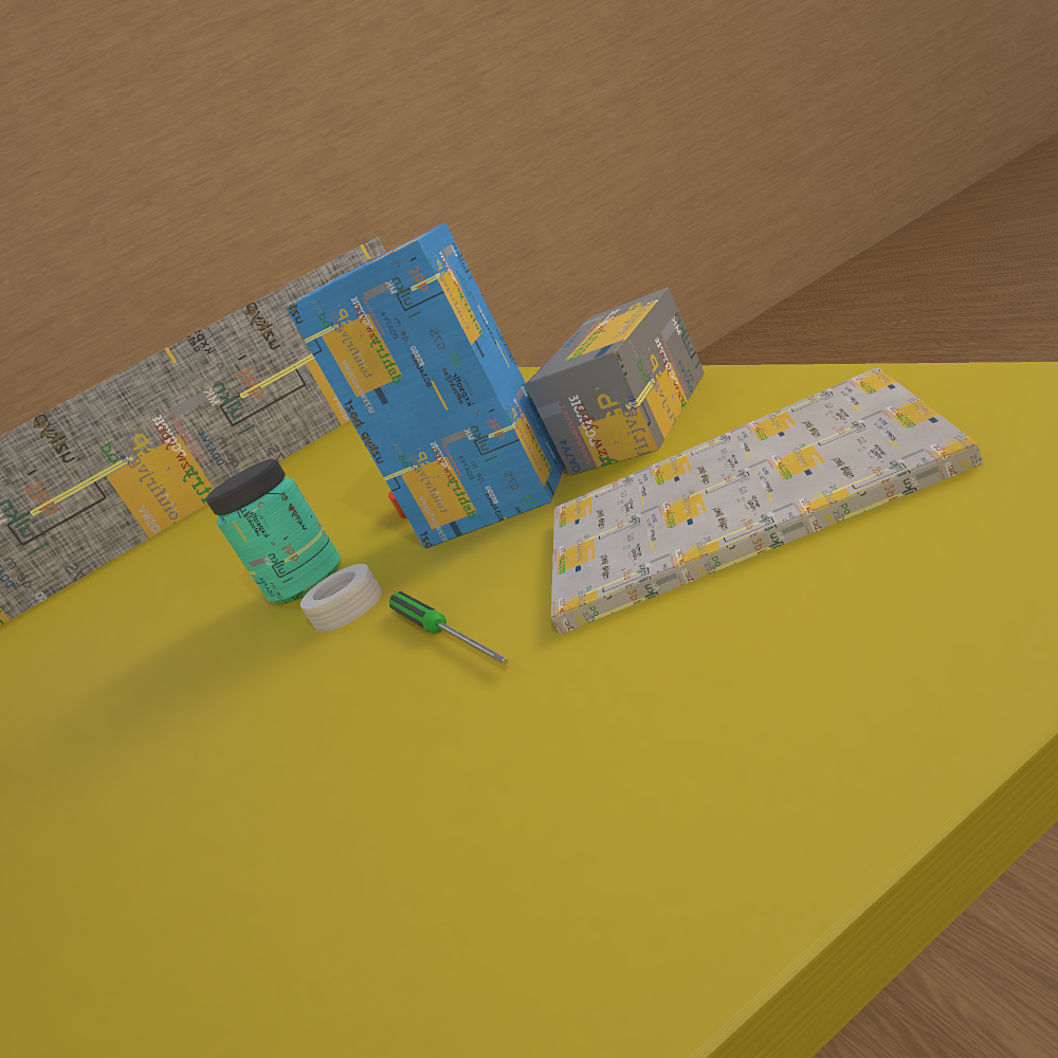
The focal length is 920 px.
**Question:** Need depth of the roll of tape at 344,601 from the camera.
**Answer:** Around 58.8 centimetres.

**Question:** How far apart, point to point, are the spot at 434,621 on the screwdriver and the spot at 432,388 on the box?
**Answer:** roughly 16.5 centimetres

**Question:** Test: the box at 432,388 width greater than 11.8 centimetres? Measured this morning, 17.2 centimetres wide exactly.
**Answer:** yes

